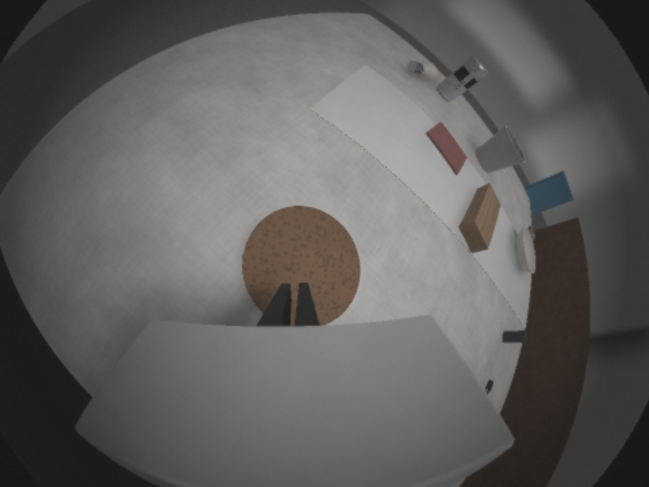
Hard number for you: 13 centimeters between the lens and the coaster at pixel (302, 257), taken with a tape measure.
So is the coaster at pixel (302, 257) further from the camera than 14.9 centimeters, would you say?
no

